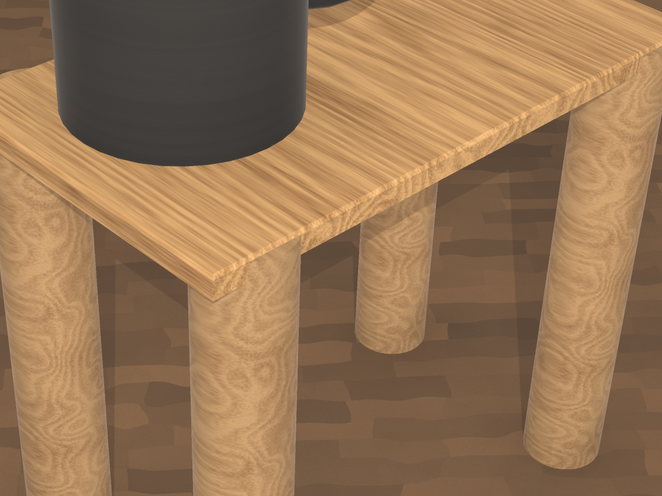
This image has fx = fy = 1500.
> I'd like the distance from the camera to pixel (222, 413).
about 38.1 cm
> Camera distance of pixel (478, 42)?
about 44.4 cm
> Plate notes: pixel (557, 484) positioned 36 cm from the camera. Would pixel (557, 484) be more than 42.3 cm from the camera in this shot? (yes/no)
no
